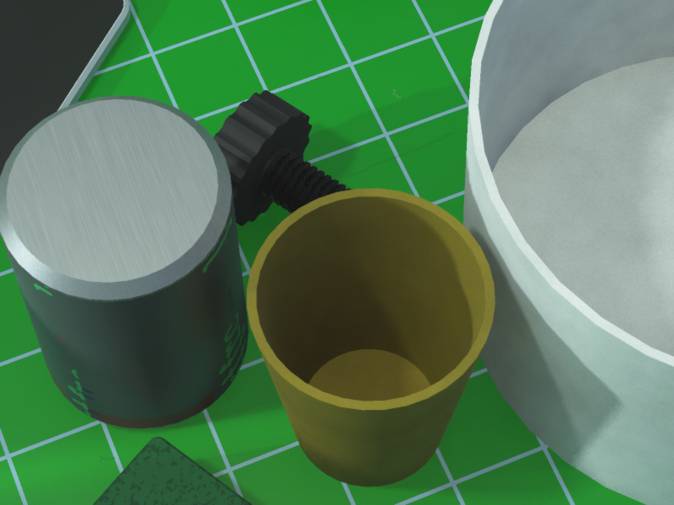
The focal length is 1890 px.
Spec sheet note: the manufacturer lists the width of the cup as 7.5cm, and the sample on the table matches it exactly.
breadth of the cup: 7.5cm
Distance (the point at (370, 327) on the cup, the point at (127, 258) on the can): 12.1cm
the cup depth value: 67.1cm
